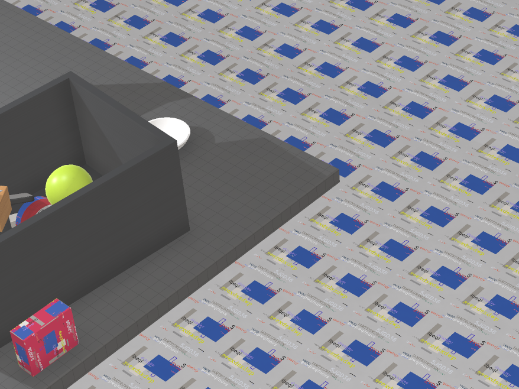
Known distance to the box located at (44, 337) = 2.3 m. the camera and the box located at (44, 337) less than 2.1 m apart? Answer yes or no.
no
